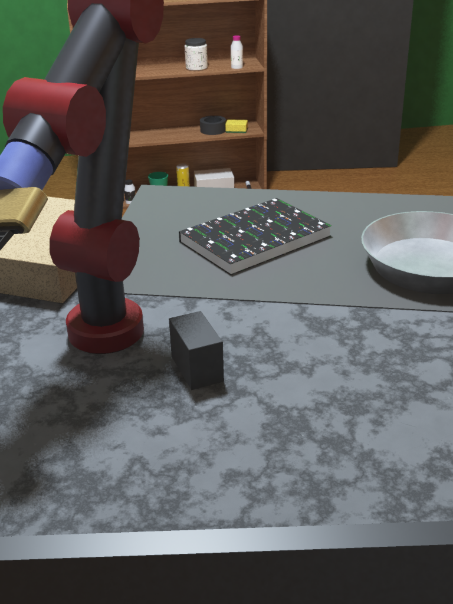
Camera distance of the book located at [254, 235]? 1392 millimetres or so.
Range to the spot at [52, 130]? Depth: 932 millimetres.
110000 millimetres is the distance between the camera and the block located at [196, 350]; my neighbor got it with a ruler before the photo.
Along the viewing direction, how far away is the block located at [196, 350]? That 110000 millimetres doesn't fit this picture. I'd estimate 1026 millimetres.
